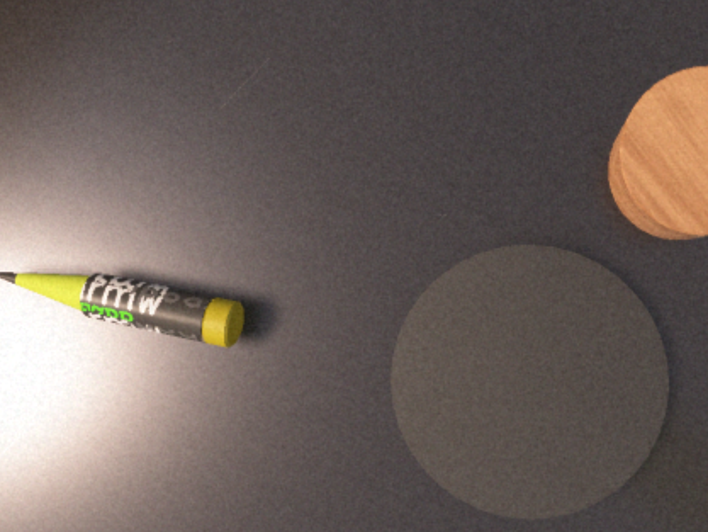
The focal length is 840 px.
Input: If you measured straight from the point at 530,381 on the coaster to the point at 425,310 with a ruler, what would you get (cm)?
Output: 4.7
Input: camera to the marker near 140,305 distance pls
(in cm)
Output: 32.5
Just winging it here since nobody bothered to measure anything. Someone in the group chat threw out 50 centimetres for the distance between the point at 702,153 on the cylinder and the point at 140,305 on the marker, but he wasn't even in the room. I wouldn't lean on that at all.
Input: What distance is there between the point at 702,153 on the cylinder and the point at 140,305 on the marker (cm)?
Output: 20.6
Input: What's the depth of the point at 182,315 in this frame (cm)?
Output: 32.1
